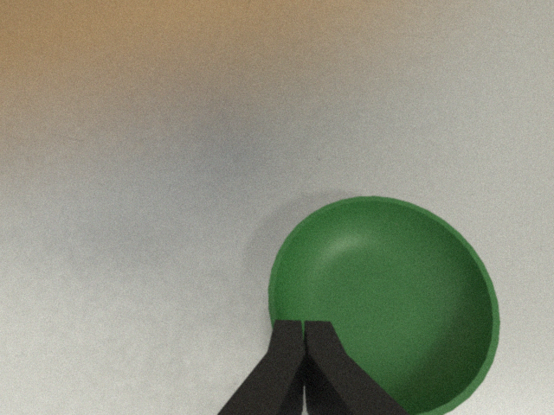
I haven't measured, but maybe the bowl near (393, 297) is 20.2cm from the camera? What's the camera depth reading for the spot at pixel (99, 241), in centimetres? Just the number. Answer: 22
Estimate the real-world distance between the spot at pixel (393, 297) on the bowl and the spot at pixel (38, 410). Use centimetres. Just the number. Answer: 18.3
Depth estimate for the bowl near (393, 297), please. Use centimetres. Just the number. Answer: 19.4
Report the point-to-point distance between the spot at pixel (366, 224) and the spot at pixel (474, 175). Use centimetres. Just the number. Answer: 8.2
